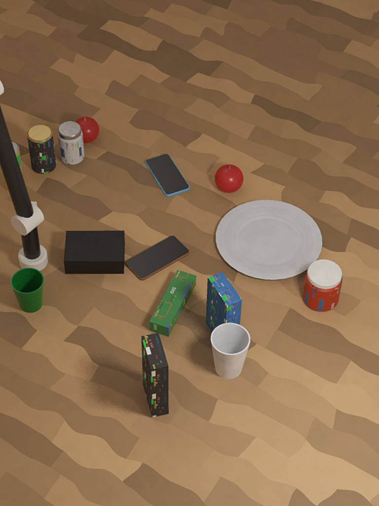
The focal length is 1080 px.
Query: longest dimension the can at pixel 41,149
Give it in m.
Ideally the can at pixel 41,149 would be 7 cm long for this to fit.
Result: 0.13 meters
